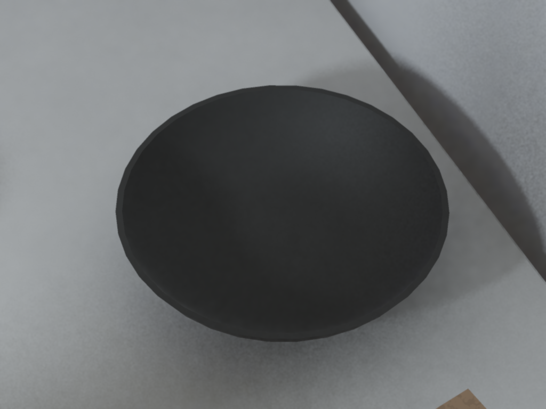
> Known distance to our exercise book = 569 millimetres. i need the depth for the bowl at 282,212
About 602 millimetres
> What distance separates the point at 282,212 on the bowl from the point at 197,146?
About 53 millimetres
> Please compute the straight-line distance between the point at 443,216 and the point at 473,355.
About 63 millimetres
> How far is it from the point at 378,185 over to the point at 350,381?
About 105 millimetres
